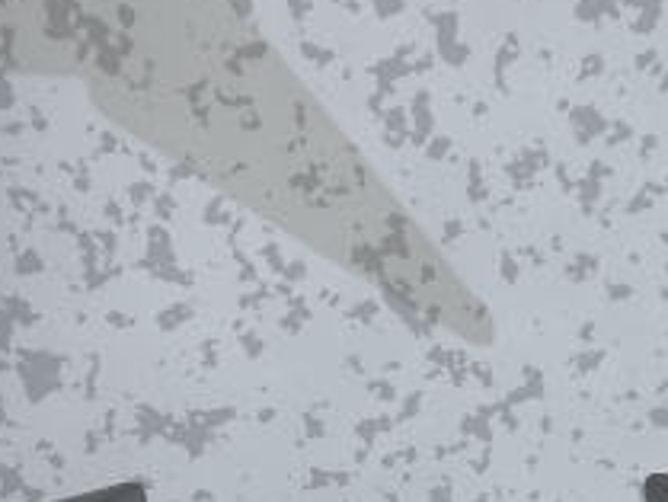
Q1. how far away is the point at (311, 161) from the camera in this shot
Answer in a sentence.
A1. That's 15.9 centimeters.

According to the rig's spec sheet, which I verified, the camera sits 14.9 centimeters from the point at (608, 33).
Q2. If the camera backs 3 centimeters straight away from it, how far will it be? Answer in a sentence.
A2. It works out to 17.9 centimeters.

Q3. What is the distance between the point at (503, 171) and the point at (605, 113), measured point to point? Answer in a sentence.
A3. It comes to 2.3 centimeters.

